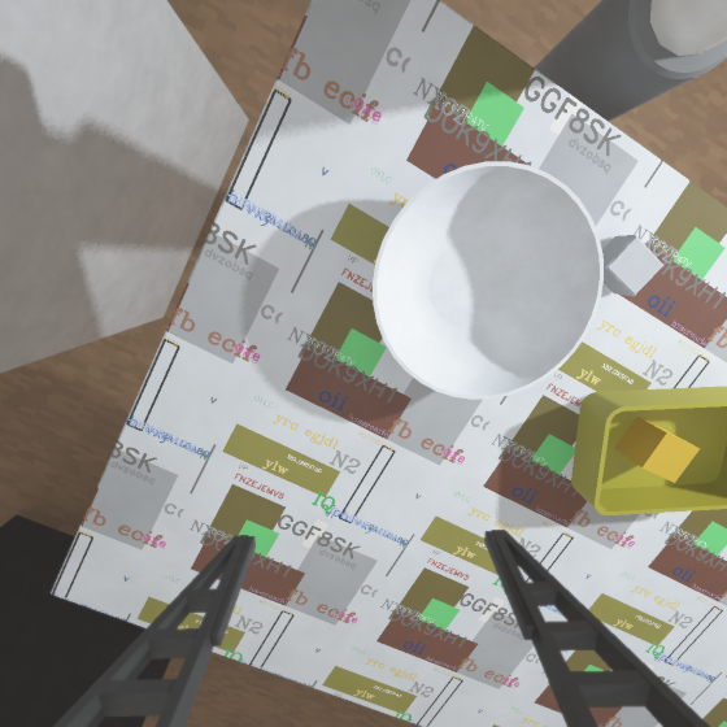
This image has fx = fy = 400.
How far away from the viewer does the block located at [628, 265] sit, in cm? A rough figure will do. 31cm
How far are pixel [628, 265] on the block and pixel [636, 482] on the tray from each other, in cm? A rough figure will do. 22cm
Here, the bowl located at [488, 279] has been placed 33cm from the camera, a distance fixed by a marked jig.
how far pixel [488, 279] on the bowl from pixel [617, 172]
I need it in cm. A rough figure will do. 13cm
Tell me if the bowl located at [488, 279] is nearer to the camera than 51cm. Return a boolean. True
